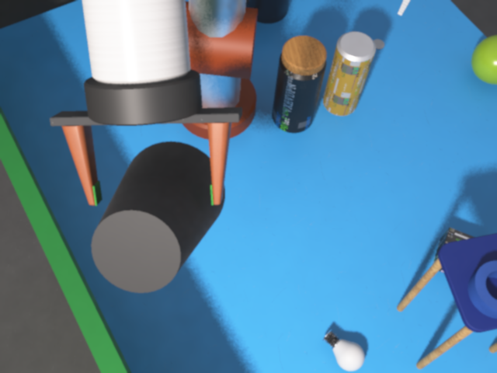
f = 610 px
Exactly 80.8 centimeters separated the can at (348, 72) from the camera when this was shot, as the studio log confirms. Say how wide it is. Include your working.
Depth: about 80.8 cm (as stated)
Opposite edges: (331, 68), (365, 79)
Size in the image = sqrt((365 - 331)^2 + (79 - 68)^2) = 36 px
Actual size = depth * size in the image / focal length = 80.8 * 36 / 610 = 4.8 cm
